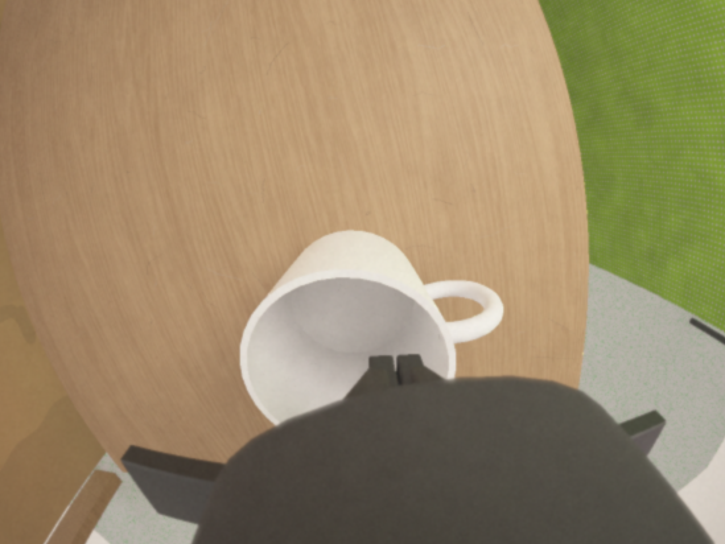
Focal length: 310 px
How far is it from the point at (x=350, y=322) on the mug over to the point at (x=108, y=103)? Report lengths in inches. 10.6
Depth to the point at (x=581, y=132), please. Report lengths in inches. 20.7
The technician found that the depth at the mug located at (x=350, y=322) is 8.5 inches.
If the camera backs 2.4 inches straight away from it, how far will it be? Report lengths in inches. 10.9
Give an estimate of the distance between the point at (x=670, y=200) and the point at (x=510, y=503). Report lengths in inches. 23.8
